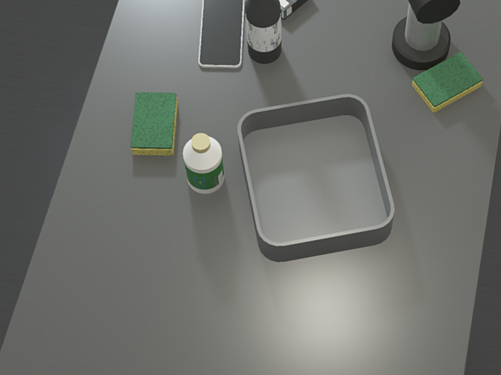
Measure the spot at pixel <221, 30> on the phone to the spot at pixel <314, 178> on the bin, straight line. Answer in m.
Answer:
Approx. 0.34 m.
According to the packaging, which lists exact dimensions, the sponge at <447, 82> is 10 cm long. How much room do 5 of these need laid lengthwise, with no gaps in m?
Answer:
0.5 m.
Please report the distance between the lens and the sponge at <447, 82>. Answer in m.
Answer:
Approx. 2.02 m.
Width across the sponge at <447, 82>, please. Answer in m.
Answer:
Approx. 0.07 m.
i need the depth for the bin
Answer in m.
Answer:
Approx. 1.96 m.
